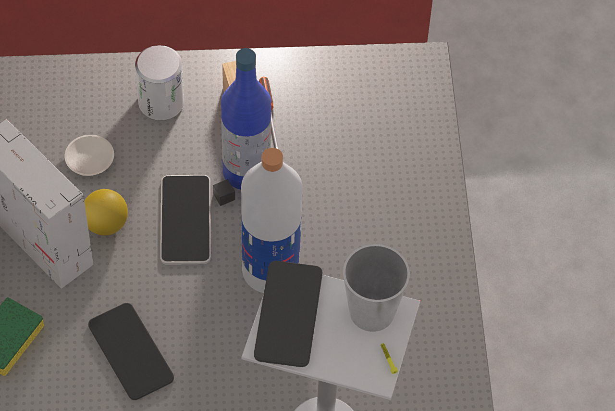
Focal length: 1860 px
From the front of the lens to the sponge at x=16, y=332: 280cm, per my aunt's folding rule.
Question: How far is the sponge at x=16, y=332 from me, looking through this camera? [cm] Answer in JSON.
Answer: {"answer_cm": 280}

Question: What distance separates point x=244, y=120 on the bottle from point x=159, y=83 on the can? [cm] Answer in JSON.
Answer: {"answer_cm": 21}

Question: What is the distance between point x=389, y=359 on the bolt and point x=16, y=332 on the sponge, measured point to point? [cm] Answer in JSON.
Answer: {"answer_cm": 65}

